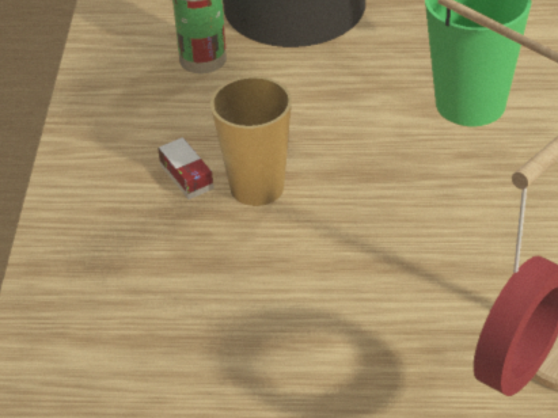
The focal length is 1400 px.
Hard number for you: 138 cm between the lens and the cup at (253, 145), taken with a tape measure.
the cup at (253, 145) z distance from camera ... 138 cm.
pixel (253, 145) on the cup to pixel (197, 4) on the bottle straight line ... 24 cm.
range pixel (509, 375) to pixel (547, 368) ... 19 cm.
